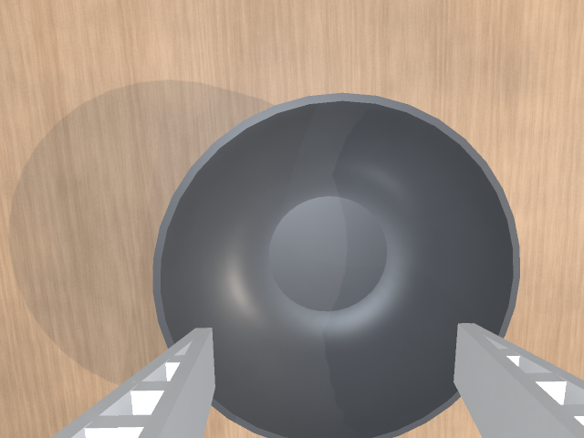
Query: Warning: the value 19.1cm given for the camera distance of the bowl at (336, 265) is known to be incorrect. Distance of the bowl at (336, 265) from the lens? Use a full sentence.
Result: The distance between the lens and the bowl at (336, 265) is 23.2cm.
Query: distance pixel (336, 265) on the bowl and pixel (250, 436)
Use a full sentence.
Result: A straight line from pixel (336, 265) on the bowl to pixel (250, 436) would be 10.7cm long.
